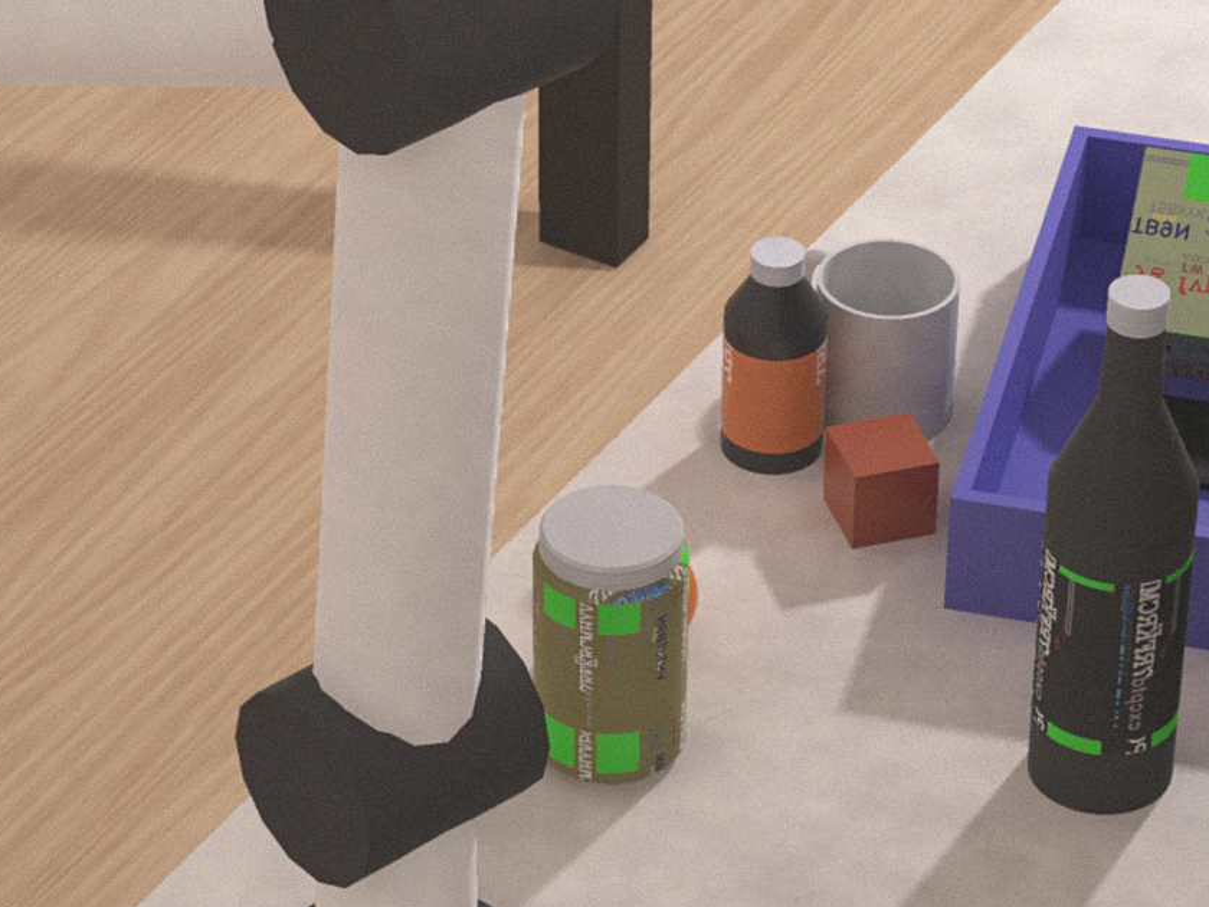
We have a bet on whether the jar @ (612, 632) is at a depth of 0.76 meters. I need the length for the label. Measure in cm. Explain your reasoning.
Distance from the camera ≈ 268.3 cm
Endpoints: (610, 485), (610, 783)
Span in pixels = 783 − 485 = 298 px
Focal length ≈ 5220 px
Physical span = distance from the camera × span in pixels ÷ focal length = 268.3 × 298 ÷ 5220 = 15.3 cm
